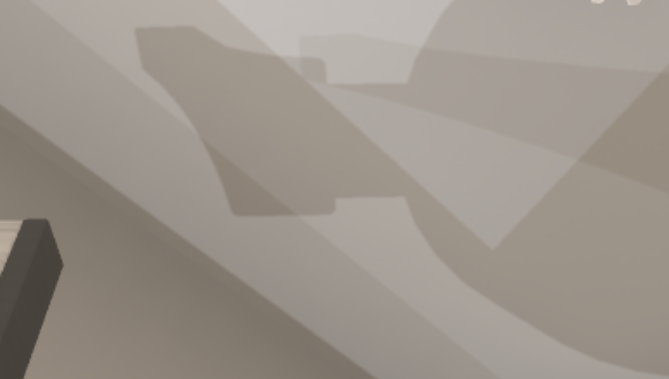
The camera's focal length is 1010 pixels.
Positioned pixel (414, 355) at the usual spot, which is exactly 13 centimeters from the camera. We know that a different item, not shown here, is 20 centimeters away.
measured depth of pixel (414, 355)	13 centimeters
